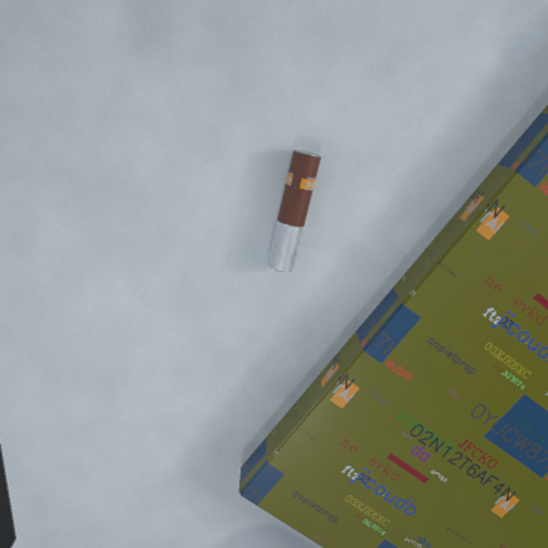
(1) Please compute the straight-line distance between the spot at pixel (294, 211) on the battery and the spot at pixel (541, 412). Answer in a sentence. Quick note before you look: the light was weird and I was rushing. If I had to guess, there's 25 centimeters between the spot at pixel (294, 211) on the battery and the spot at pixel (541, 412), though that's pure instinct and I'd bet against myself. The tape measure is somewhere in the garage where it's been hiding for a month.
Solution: From the spot at pixel (294, 211) on the battery to the spot at pixel (541, 412) it is 12.2 centimeters.
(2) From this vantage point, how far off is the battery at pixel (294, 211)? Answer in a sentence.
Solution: The distance from the camera to the battery at pixel (294, 211) is 22.9 centimeters.
